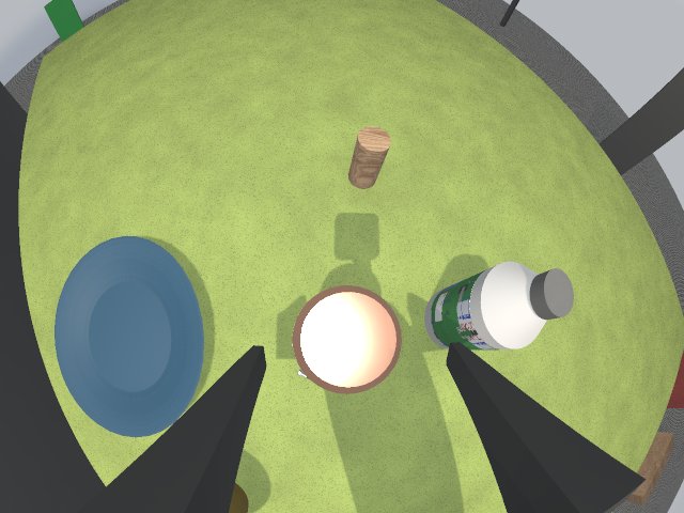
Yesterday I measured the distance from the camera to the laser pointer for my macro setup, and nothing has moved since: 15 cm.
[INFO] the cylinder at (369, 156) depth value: 24.9 cm
